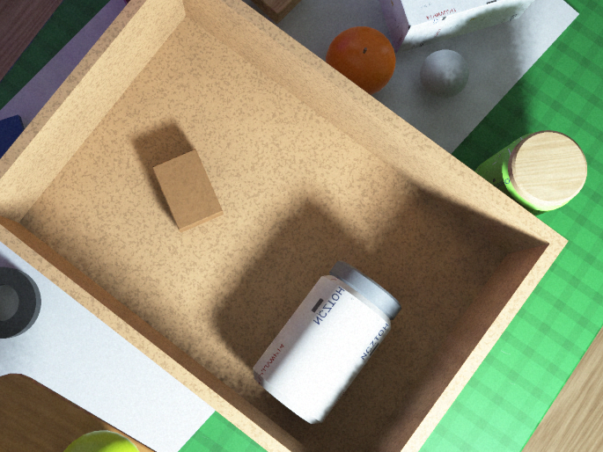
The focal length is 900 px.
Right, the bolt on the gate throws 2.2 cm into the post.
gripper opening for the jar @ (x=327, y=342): 7 cm
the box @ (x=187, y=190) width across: 4.2 cm
